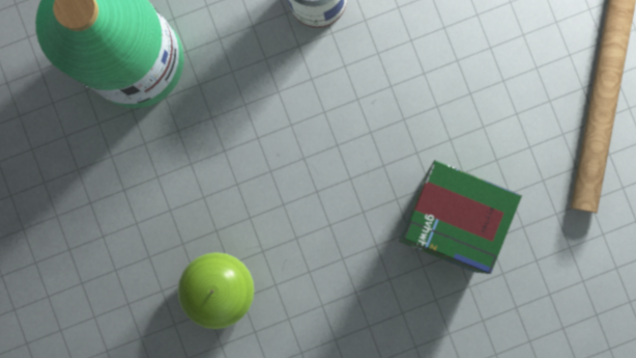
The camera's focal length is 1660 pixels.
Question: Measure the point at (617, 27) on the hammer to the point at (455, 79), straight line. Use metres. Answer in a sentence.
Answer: That's roughly 0.15 m.

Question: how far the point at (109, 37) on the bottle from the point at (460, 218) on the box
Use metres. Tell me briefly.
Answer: Looks like 0.3 m.

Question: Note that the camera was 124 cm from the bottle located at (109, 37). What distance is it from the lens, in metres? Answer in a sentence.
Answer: The answer is 1.24 m.

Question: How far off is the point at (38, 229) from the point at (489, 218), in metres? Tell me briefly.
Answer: Straight line: 0.45 m.

